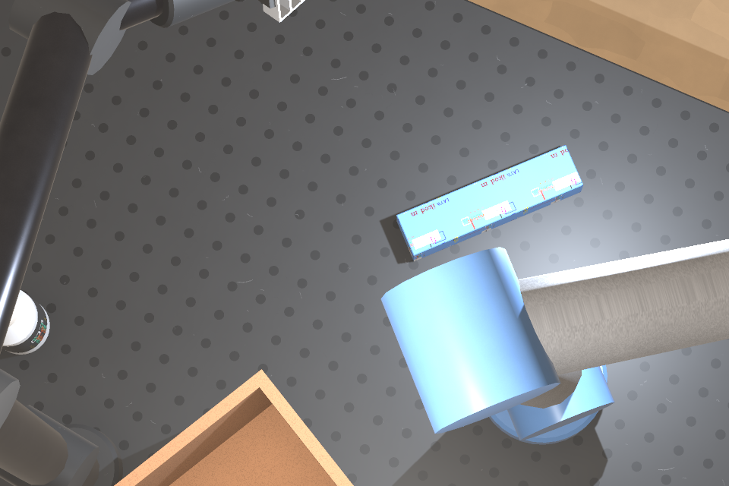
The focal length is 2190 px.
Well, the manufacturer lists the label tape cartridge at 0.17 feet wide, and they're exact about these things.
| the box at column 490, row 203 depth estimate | 7 feet. |
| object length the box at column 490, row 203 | 0.6 feet. |
